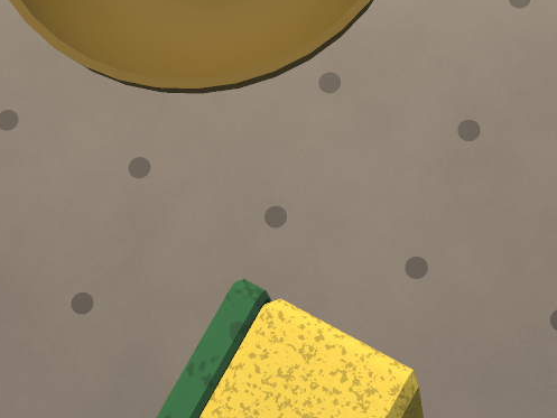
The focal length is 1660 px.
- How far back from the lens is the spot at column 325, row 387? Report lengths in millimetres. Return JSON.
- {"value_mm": 266}
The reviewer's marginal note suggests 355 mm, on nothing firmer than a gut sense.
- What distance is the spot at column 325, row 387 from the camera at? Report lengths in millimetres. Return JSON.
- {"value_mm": 266}
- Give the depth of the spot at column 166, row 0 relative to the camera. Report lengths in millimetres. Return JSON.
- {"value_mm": 563}
